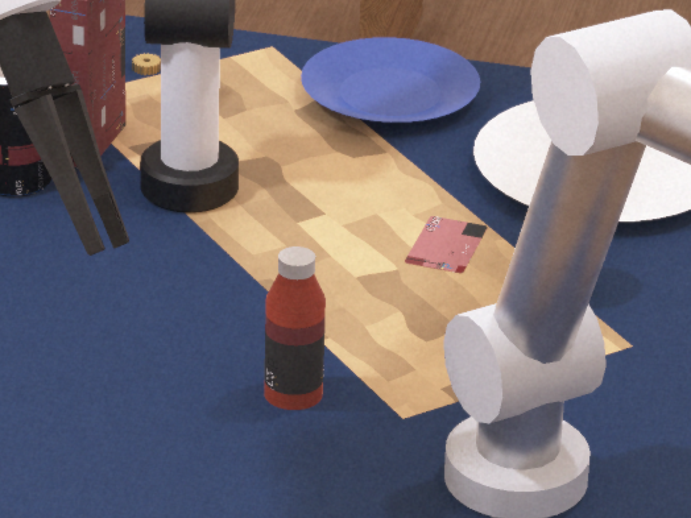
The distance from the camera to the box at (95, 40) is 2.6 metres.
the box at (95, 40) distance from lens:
2.6 metres
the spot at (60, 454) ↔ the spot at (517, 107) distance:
0.61 metres
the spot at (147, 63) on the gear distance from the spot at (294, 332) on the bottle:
0.54 metres
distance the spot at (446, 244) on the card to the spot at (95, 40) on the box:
0.33 metres
